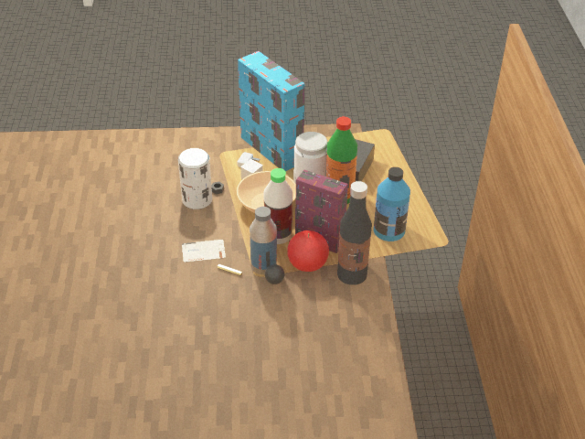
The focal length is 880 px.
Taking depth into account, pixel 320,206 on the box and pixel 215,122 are 1.49 m apart.
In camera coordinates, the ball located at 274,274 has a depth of 1.71 m.
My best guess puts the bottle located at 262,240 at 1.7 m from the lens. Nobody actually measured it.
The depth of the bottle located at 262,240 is 1.69 m.
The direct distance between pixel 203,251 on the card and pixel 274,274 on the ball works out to 0.18 m.
